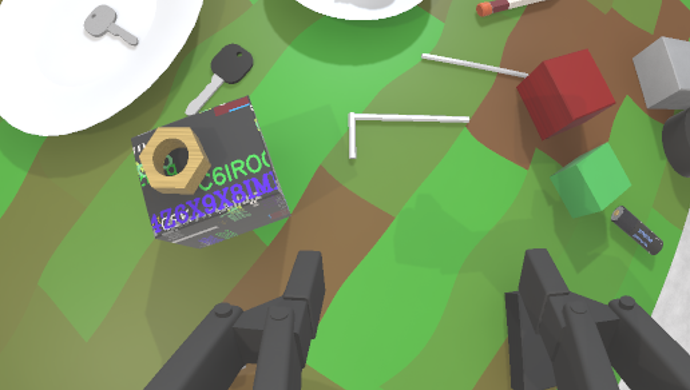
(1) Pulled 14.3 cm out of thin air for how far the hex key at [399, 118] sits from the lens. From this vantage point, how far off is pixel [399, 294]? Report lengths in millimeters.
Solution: 247 mm
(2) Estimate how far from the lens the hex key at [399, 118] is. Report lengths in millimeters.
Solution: 263 mm
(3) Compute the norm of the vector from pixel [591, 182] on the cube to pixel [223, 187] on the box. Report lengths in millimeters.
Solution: 216 mm
